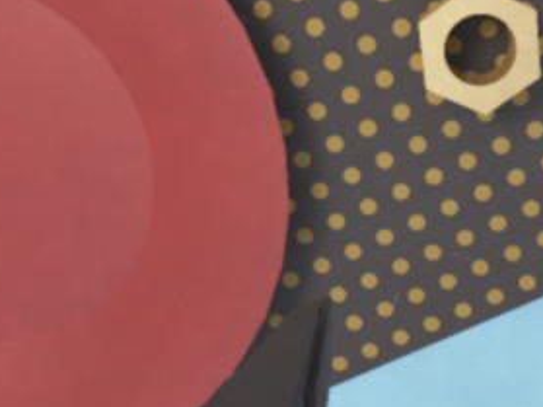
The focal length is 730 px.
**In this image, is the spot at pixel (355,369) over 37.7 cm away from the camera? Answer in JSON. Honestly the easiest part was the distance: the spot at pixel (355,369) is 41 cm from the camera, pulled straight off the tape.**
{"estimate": true}

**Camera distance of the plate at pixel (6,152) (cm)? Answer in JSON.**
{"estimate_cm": 39.6}

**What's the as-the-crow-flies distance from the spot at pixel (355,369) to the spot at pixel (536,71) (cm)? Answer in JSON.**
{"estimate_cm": 19.3}

